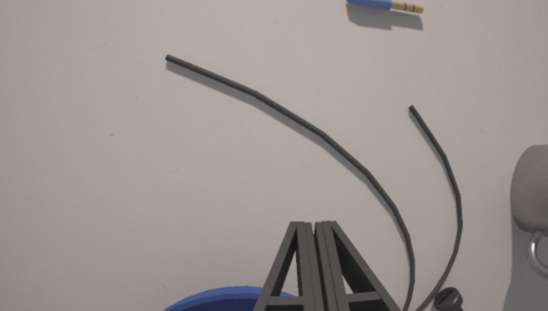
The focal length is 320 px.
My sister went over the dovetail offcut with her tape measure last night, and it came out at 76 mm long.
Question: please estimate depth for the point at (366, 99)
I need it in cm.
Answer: 21 cm

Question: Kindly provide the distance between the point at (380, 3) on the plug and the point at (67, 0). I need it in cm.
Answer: 23.5 cm

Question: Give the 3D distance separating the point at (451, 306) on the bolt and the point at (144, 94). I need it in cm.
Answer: 27 cm

